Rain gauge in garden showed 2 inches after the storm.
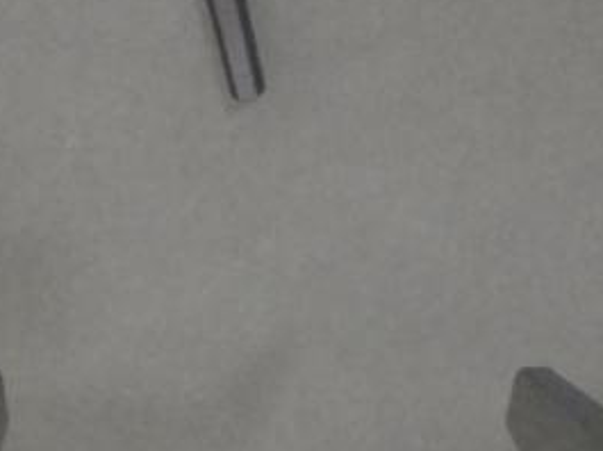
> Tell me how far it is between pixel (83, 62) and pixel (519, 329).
Around 7 inches
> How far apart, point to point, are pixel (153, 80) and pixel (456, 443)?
Around 8.6 inches
